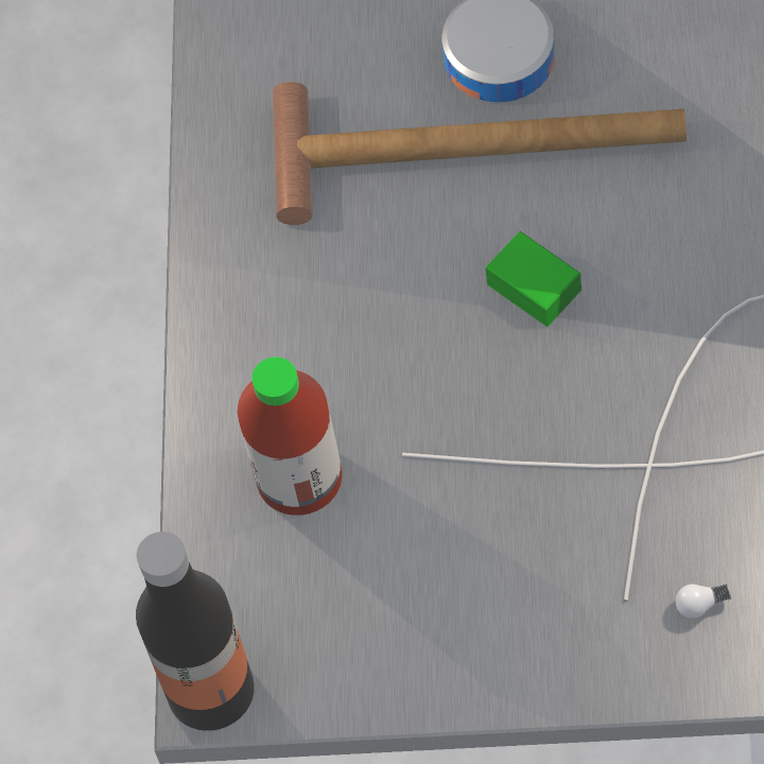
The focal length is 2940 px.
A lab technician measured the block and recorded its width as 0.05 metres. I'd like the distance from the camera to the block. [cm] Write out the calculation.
Physical span = 5.0 cm, as given
Edge pixels: (515, 303), (551, 253)
Span in the image = √((551 − 515)² + (303 − 253)²) = 62 px
Depth = focal length × physical span ÷ span in the image = 2940 × 5.0 ÷ 62 = 237.1 cm
